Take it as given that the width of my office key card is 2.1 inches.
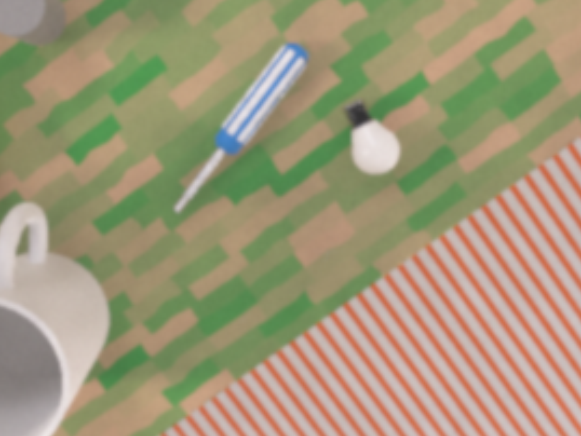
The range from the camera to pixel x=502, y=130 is 17.4 inches.
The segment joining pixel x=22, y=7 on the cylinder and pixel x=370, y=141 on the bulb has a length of 7.7 inches.
